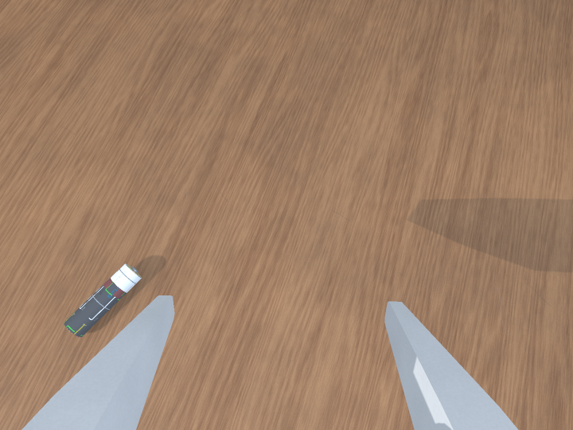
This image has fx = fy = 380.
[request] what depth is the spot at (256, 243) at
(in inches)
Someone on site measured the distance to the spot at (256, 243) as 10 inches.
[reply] 10
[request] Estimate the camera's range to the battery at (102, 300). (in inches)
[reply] 9
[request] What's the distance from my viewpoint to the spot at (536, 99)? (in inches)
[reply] 11.5
